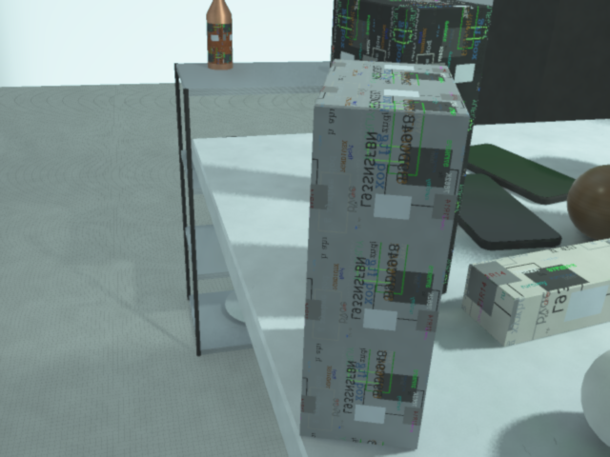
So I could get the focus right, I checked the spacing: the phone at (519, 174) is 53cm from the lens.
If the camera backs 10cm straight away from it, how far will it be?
63cm.
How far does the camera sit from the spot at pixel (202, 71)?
About 125.8cm.
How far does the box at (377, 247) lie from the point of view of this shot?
About 21.3cm.
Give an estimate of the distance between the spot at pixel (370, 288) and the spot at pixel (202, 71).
About 111.8cm.
